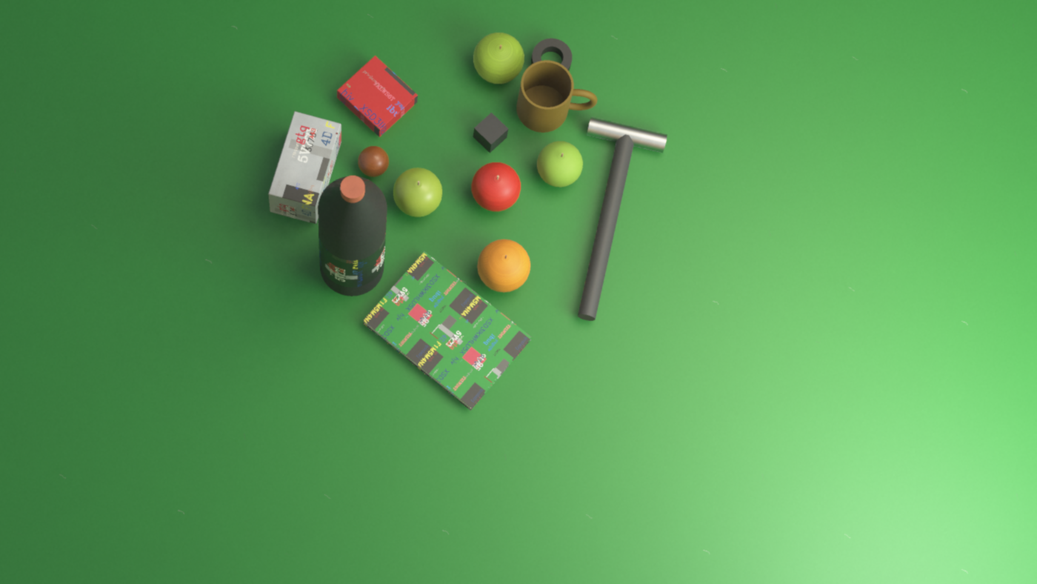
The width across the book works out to 0.13 m.
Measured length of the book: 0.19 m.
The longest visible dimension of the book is 0.19 m.
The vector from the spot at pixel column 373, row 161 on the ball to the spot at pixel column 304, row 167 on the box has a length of 0.1 m.
